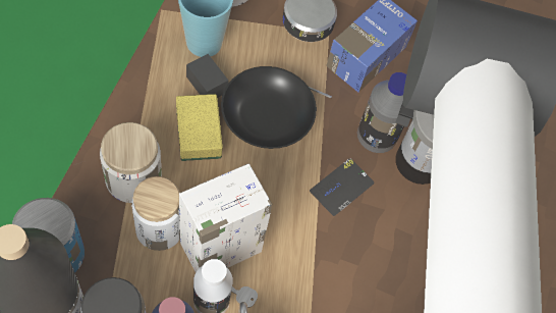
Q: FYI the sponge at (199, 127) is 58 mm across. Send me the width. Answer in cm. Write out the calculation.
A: Physical size = 5.8 cm (as stated)
Answer: 5.8 cm
